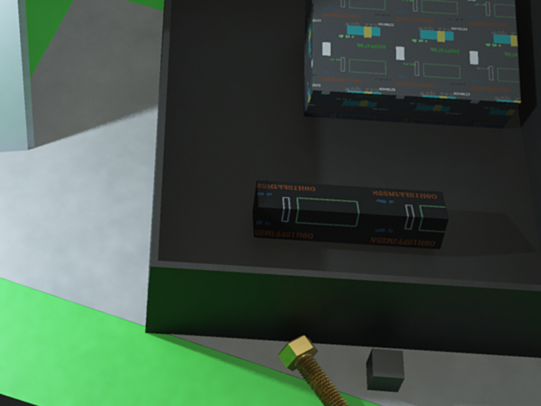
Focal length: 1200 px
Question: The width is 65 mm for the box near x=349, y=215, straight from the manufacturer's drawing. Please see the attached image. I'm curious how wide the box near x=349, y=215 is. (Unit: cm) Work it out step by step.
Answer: True size ≈ 6.5 cm (given)
No estimate is needed, so the answer is 6.5 cm.
